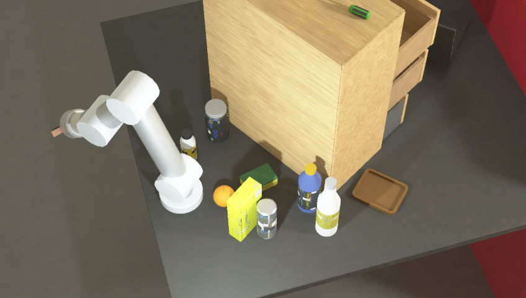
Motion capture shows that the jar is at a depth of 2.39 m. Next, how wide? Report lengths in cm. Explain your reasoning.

Distance ≈ 239.0 cm (as stated)
Edge pixels: (205, 121), (228, 119)
Apparent span = √((228 − 205)² + (121 − 119)²) = 23 px
Focal length ≈ 890 px
True span = distance × apparent span ÷ focal length = 239.0 × 23 ÷ 890 = 6.2 cm
